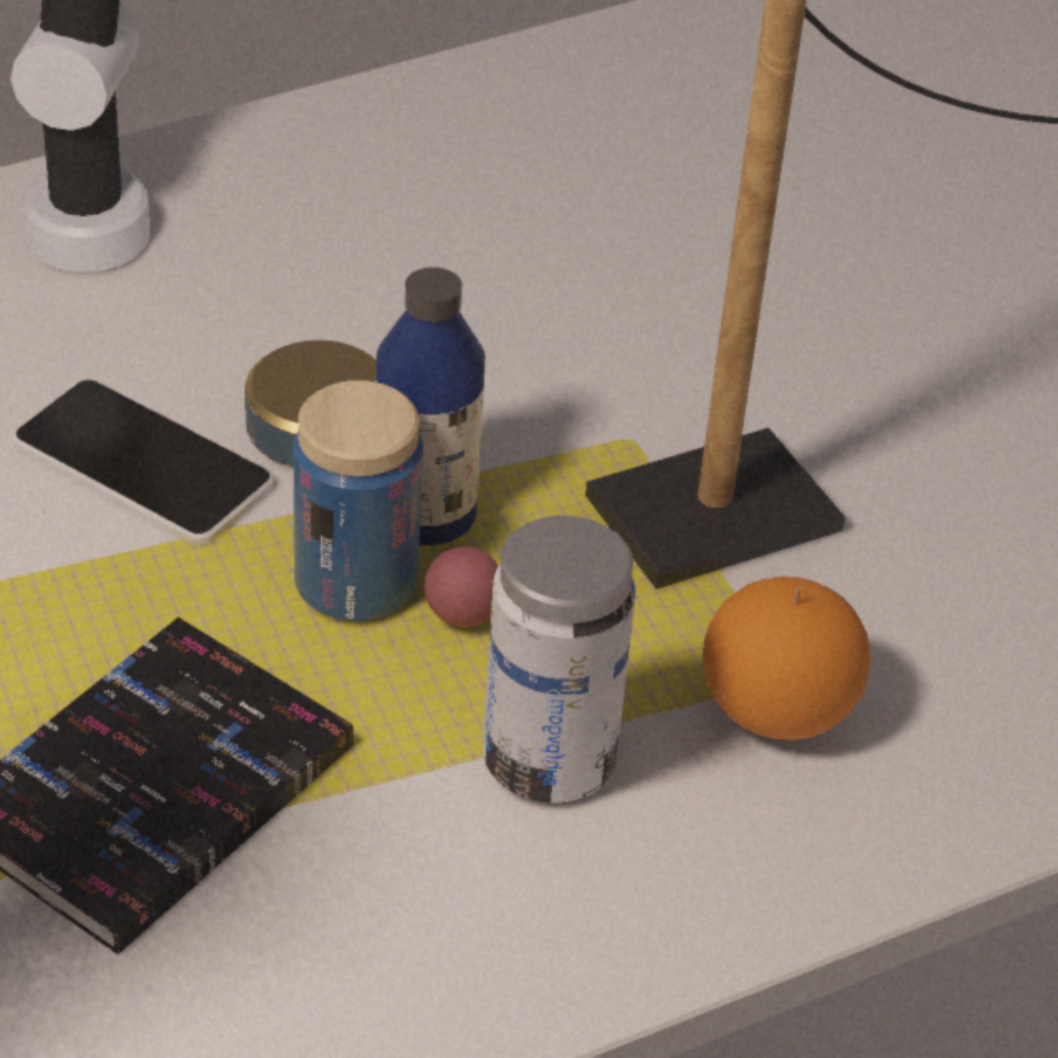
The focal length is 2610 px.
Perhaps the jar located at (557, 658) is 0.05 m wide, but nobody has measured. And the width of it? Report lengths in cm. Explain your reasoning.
Depth ≈ 125.4 cm
Edges: (490, 653), (627, 663)
Span in the image = √((627 − 490)² + (663 − 653)²) = 137 px
Physical span = depth × span in the image / focal length = 125.4 × 137 / 2610 = 6.6 cm
